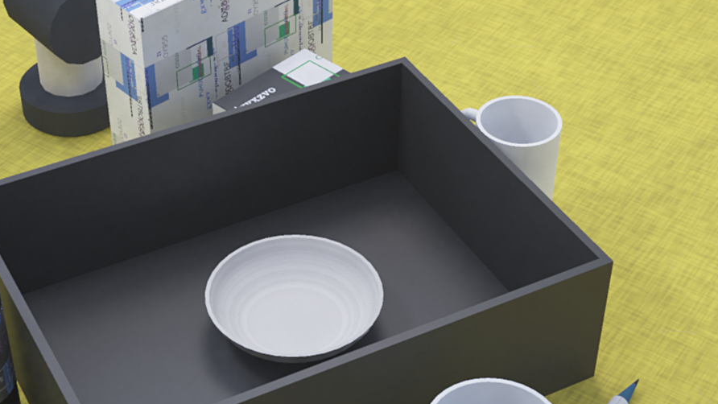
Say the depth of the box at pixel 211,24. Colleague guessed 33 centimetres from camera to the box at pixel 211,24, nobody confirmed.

128.9 centimetres

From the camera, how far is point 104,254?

123.1 centimetres

